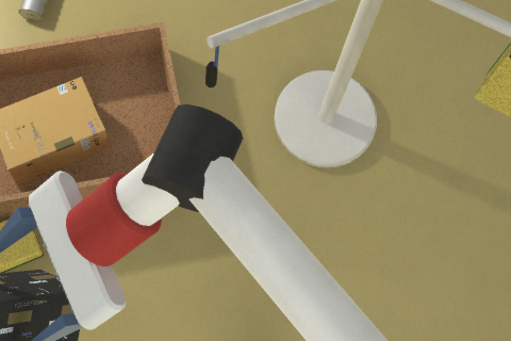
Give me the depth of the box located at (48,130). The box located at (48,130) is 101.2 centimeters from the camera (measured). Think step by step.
Depth ≈ 101.2 cm (your figure)
So the depth is 101.2 cm.
